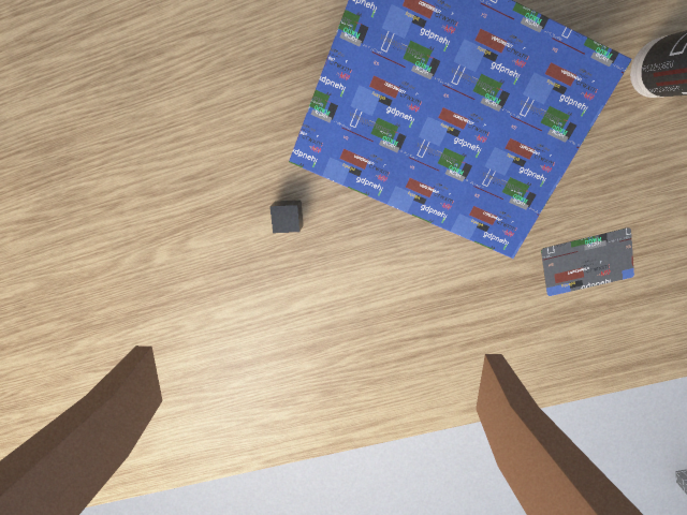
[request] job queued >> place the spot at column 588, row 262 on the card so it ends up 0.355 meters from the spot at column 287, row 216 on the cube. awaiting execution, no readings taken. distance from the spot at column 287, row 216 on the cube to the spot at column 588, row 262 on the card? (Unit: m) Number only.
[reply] 0.304
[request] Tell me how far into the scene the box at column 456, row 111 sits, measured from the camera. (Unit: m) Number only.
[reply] 0.305
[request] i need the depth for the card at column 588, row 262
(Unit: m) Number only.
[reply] 0.416
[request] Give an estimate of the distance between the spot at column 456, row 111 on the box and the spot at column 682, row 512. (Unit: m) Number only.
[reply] 2.146
